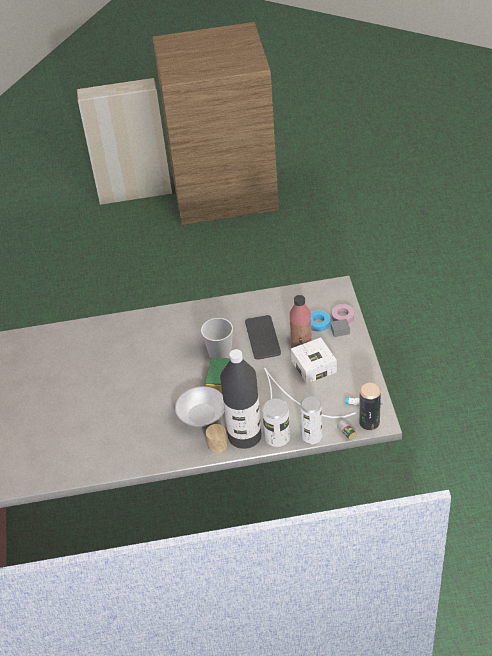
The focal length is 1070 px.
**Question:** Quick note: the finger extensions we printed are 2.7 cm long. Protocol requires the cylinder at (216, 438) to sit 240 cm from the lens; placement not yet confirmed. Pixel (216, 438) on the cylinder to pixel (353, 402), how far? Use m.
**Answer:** 0.38 meters

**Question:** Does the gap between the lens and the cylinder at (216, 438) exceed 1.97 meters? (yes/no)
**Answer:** yes

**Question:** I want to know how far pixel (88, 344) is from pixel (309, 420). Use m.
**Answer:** 0.74 meters

